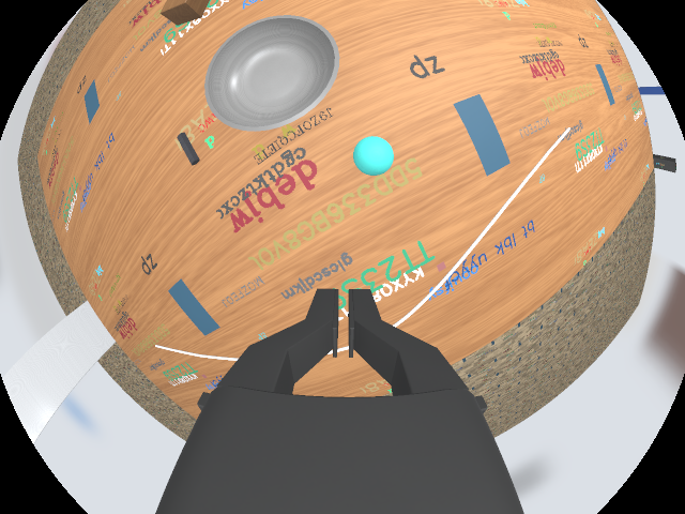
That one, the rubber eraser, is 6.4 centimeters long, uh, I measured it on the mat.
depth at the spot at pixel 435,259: 17.4 centimeters
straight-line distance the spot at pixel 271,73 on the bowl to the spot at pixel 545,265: 31.5 centimeters
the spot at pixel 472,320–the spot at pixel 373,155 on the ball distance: 18.6 centimeters
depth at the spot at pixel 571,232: 16.3 centimeters
